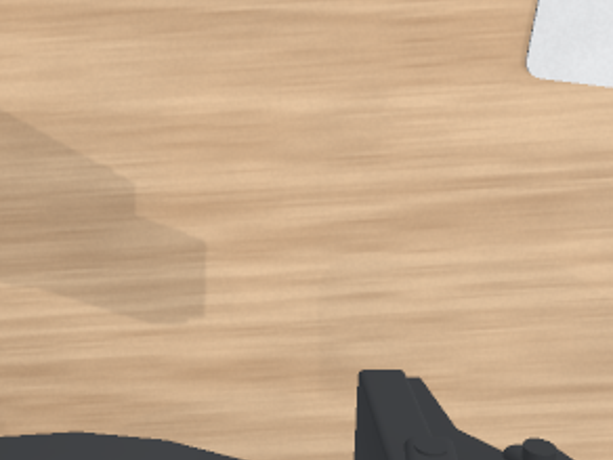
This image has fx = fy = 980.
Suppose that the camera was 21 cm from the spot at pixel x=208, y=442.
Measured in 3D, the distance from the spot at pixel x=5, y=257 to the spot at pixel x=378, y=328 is 8 cm.
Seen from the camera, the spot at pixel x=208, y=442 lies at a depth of 21 cm.
